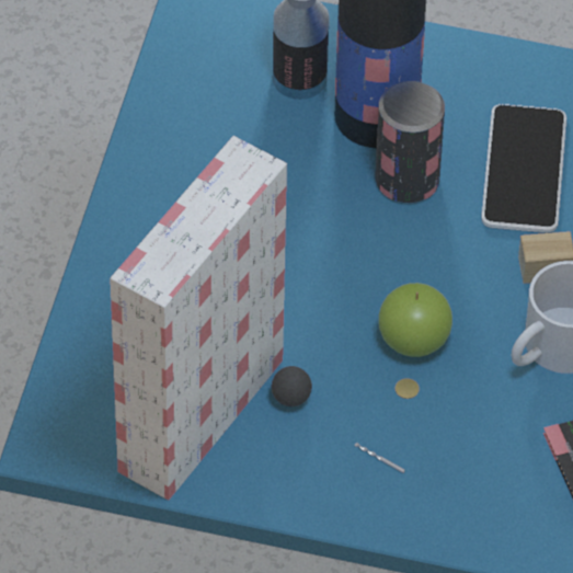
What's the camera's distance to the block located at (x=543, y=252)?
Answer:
3.77 m
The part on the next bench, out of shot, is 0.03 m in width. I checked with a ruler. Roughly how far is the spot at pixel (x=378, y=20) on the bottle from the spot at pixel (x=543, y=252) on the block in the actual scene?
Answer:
0.28 m
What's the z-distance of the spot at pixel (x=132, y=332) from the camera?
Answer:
3.45 m
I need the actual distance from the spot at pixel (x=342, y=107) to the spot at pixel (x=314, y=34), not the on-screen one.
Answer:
0.08 m
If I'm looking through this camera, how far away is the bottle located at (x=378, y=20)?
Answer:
3.74 m
